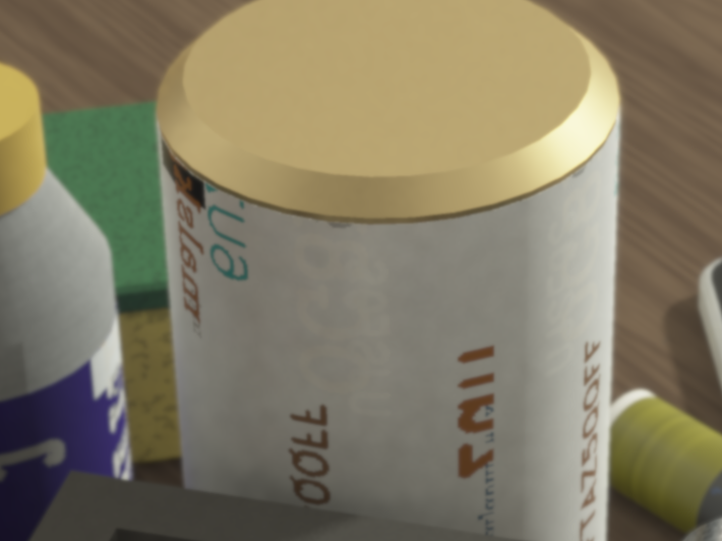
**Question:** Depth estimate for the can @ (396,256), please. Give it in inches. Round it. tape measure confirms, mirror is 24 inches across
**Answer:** 15 inches

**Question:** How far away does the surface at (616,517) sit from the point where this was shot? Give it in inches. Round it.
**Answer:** 20 inches

